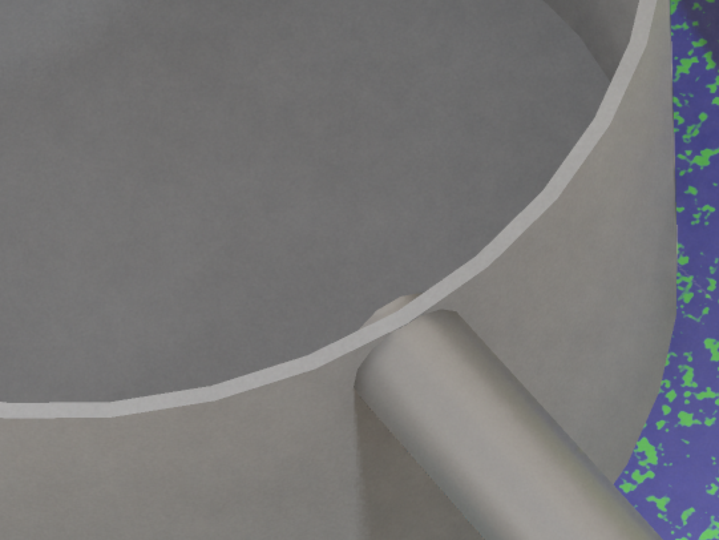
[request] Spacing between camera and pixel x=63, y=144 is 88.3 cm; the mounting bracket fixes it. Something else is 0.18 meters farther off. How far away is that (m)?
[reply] 1.063 meters
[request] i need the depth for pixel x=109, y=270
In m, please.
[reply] 0.87 meters
